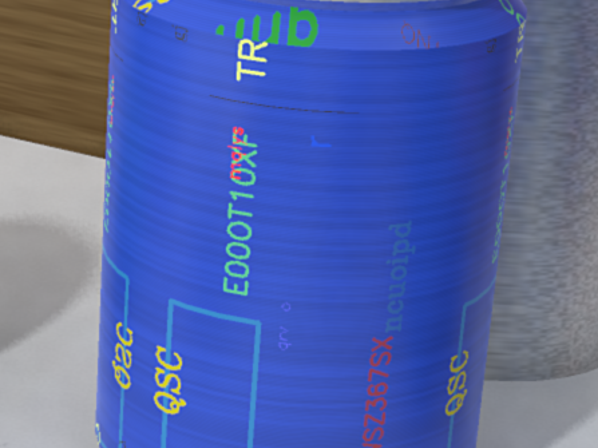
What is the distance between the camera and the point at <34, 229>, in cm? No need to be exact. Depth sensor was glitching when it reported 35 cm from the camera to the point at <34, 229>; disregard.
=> 48 cm
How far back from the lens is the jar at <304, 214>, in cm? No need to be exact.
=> 32 cm
